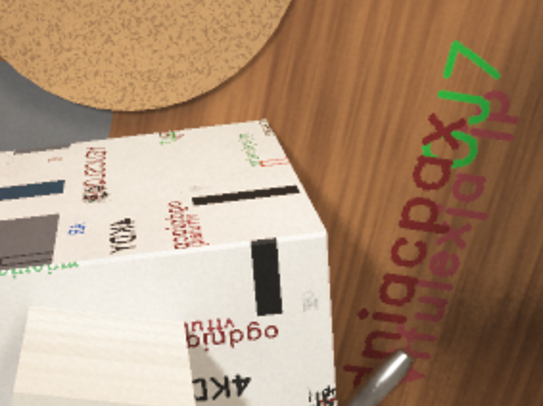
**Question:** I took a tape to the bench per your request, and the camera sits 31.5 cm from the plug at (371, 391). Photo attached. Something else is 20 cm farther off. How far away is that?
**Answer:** 51.5 cm

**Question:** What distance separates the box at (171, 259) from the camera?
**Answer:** 20 cm

